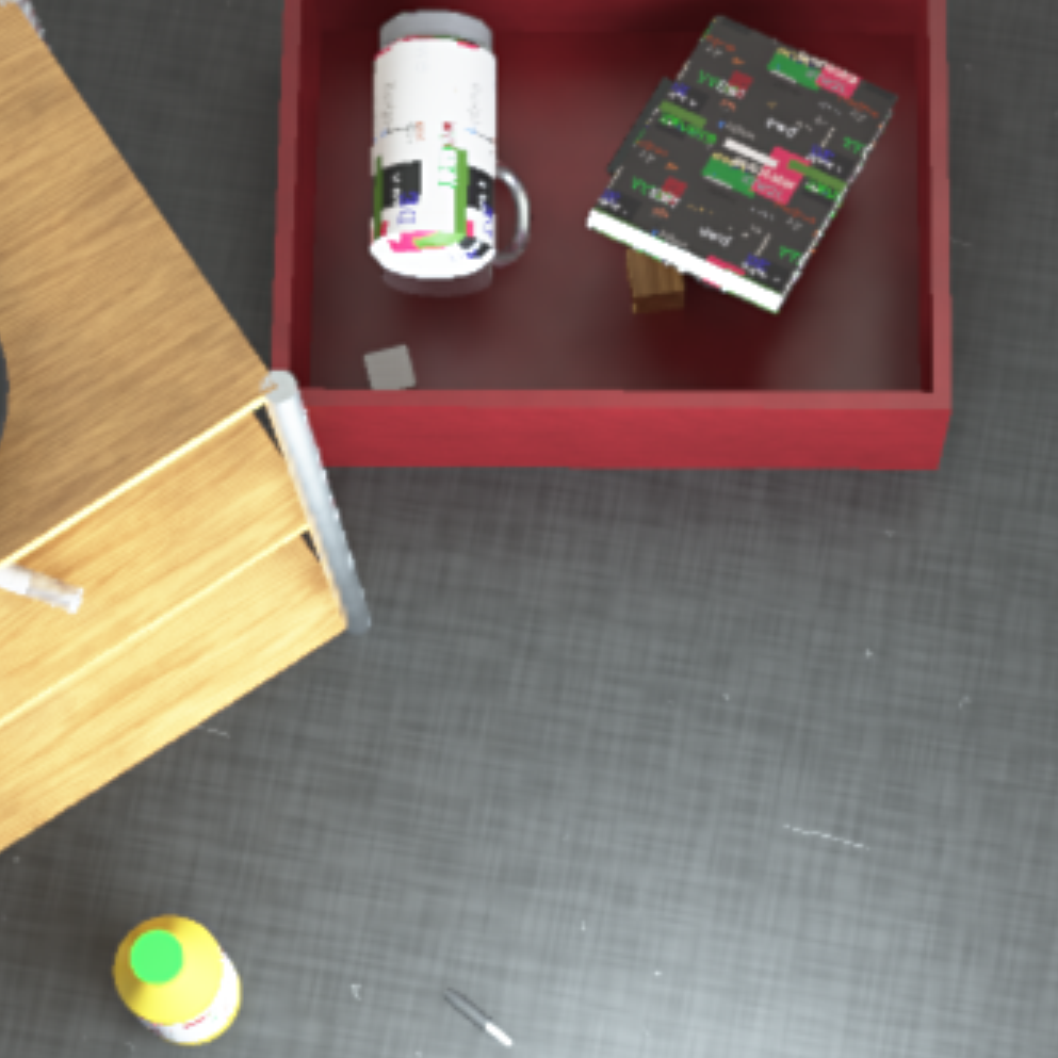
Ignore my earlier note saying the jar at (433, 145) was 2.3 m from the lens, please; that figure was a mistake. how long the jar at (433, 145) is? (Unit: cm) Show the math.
Distance from the camera ≈ 215.9 cm
Edge pixels: (433, 11), (433, 276)
Size in pixels = 276 − 11 = 265 px
Focal length ≈ 3640 px
Actual size = distance from the camera × size in pixels / focal length = 215.9 × 265 / 3640 = 15.7 cm
